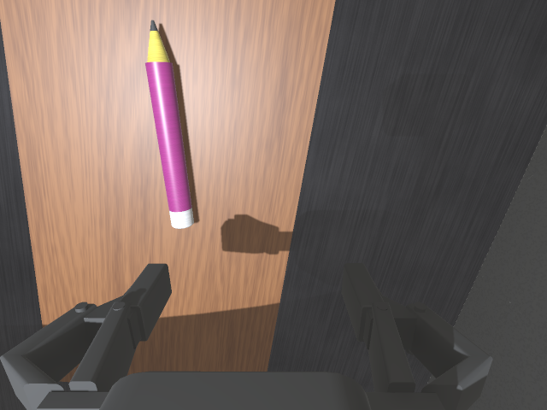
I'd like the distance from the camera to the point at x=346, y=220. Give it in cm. Close to 26.4cm.
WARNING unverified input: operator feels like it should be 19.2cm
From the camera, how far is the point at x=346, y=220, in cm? Maybe 26.4cm.
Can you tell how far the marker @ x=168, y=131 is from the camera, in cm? About 21.5cm.
